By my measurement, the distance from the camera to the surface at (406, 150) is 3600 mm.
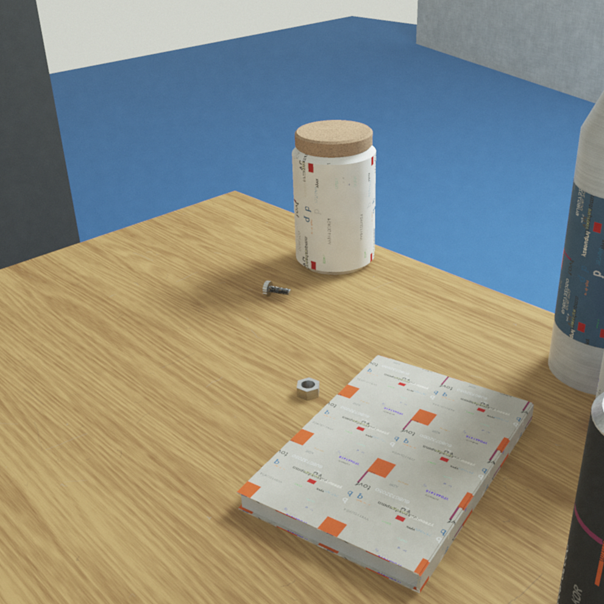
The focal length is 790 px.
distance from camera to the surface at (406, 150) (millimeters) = 3600
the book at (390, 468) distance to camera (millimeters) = 533
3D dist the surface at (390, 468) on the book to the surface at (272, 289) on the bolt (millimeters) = 291
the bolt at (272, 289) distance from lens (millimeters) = 780
